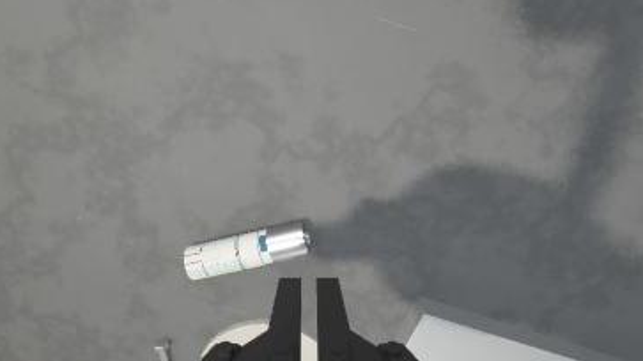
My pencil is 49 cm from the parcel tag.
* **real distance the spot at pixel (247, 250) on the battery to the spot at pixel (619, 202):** 19.4 cm
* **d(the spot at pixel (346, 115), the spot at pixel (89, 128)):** 12.8 cm
